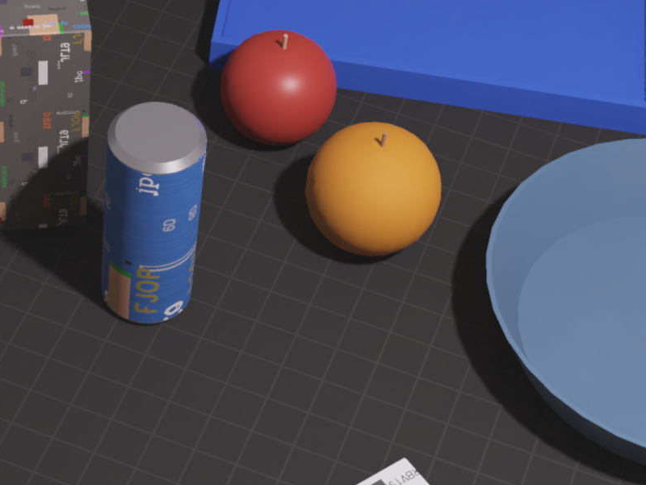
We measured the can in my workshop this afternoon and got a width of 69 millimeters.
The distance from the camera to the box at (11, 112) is 1330 millimeters.
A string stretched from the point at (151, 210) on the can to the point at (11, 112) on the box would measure 142 millimeters.
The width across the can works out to 69 millimeters.
